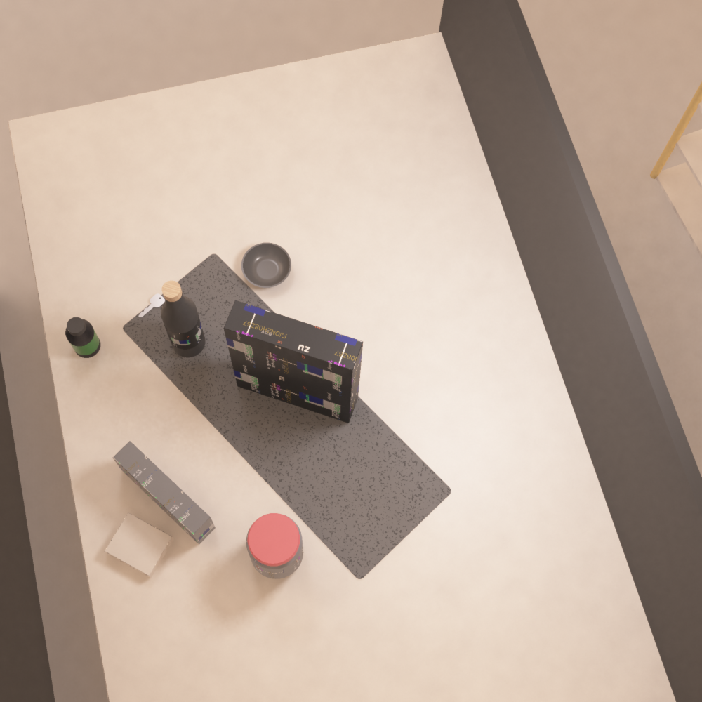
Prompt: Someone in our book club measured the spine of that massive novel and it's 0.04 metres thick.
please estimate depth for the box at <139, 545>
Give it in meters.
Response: 1.75 metres.

